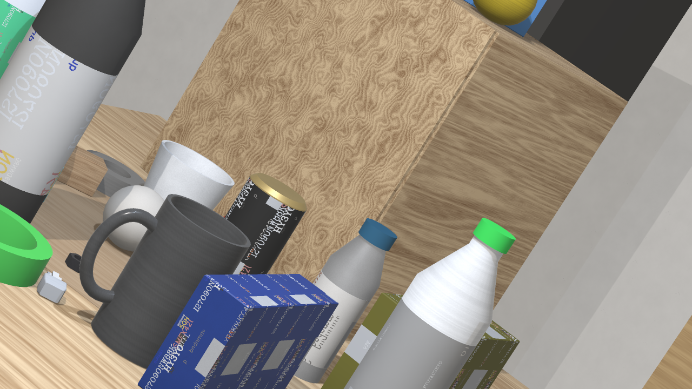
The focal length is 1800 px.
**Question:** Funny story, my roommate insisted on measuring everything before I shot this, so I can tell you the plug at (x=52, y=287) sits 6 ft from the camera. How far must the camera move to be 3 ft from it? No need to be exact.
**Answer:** 3 ft.

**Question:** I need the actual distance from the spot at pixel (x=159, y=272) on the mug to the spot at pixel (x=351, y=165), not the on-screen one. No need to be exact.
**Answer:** 2 ft.

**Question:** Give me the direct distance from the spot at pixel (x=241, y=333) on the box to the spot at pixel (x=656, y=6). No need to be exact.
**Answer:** 8 ft.

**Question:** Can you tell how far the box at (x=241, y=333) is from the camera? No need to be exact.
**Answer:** 6 ft.

